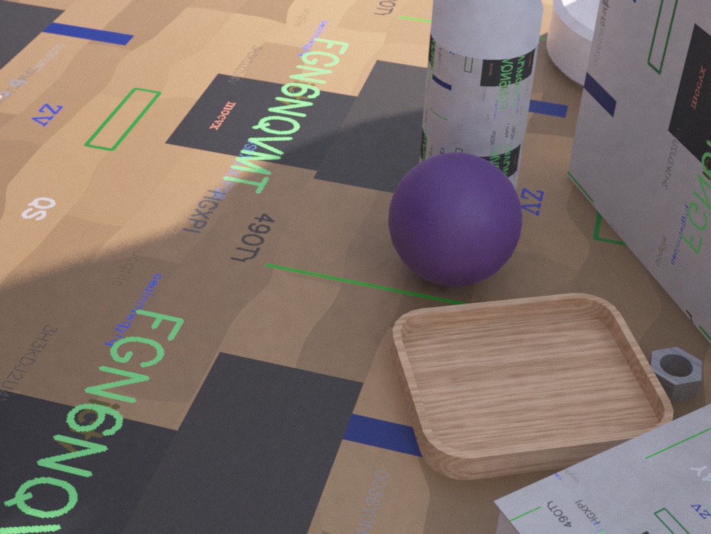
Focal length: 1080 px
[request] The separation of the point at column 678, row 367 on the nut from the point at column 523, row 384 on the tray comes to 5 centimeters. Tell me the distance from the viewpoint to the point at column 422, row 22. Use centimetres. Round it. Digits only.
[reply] 52
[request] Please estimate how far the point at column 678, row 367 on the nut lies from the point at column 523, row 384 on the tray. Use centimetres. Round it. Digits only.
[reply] 5
